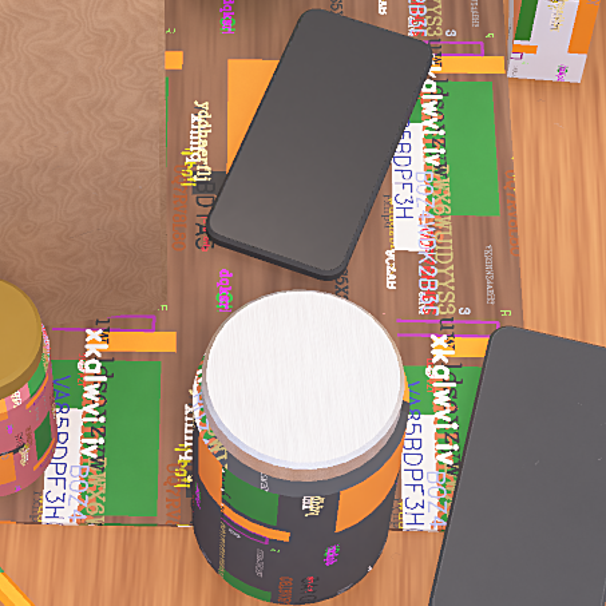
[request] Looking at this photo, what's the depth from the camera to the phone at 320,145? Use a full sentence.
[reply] The scene depth at the phone at 320,145 is 118 cm.
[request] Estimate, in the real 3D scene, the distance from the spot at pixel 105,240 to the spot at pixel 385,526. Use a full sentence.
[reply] Going straight from the spot at pixel 105,240 to the spot at pixel 385,526 covers 18 cm.
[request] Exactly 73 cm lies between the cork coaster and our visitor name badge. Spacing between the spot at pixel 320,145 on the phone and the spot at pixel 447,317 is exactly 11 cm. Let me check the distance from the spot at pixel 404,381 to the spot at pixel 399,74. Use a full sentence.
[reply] A straight line from the spot at pixel 404,381 to the spot at pixel 399,74 would be 26 cm long.
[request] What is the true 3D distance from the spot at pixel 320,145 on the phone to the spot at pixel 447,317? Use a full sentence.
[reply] The straight-line distance between the spot at pixel 320,145 on the phone and the spot at pixel 447,317 is 11 cm.
